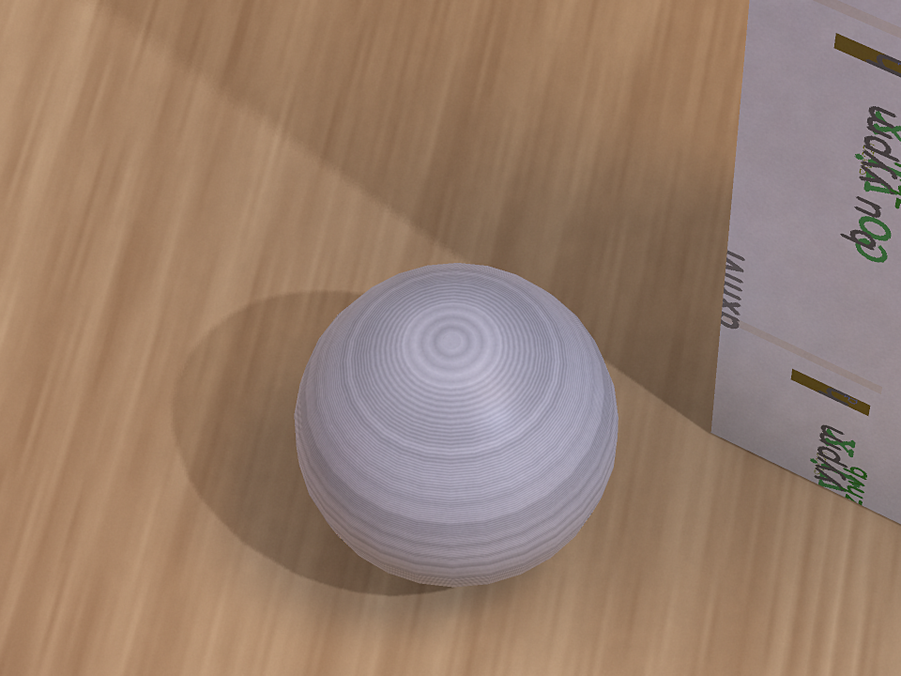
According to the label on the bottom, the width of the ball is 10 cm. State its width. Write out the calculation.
Actual size: about 10.0 cm (as stated)
So the width is 10.0 cm.
